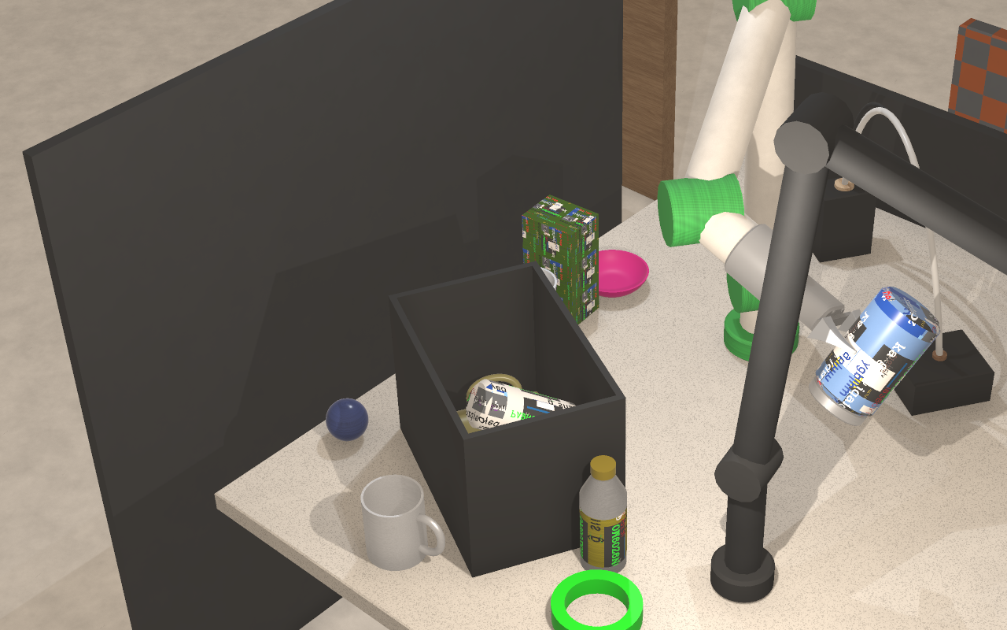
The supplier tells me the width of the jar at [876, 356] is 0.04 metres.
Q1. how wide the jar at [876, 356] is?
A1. 0.04 metres

